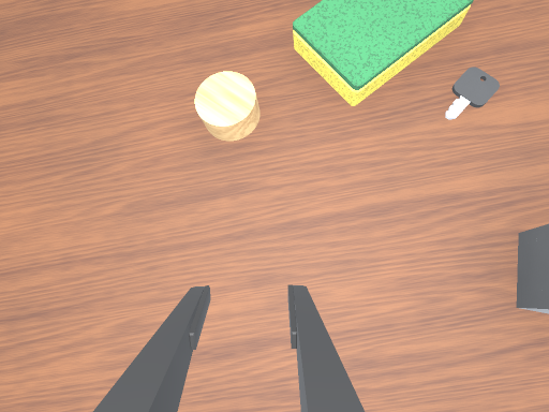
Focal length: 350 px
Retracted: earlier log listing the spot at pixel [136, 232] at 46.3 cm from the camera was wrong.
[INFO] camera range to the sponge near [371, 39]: 22.2 cm
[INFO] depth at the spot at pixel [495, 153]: 22.2 cm
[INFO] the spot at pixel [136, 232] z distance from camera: 23.1 cm
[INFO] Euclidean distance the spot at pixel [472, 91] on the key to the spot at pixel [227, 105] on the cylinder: 16.3 cm
